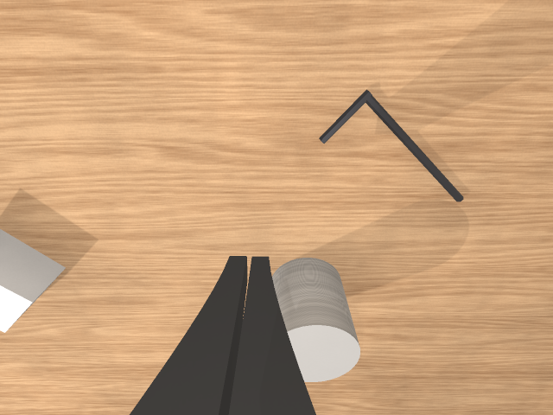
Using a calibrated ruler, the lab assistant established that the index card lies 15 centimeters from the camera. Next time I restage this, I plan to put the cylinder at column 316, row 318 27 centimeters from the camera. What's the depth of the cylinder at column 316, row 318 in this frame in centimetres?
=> Roughly 14 centimeters
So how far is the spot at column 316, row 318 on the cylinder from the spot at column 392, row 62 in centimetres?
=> Roughly 12.3 centimeters
